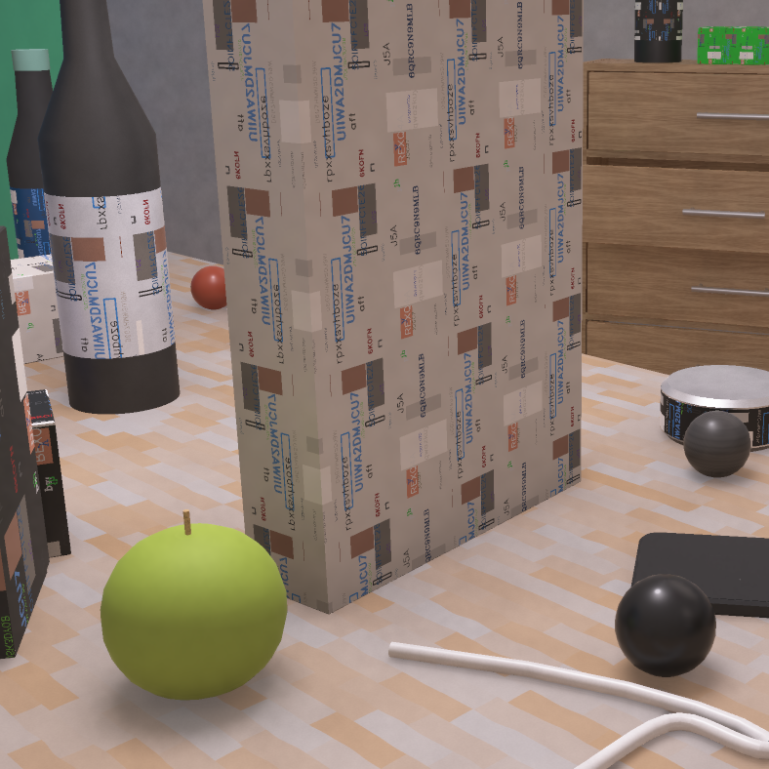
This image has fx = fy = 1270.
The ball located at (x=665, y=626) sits 51.8 cm from the camera.
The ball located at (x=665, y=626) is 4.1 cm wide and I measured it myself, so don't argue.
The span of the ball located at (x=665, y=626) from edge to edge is 4.1 cm.
